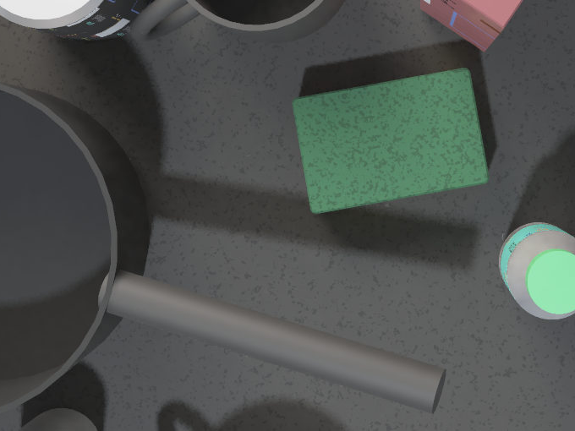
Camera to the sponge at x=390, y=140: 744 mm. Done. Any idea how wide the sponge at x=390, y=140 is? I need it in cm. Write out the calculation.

Distance = 74.4 cm (as stated)
Edge pixels: (380, 83), (400, 198)
Size in the image = sqrt((400 - 380)**2 + (198 - 83)**2) = 117 px
Focal length ~ 1390 px
True size = distance * size in the image / focal length = 74.4 * 117 / 1390 = 6.3 cm
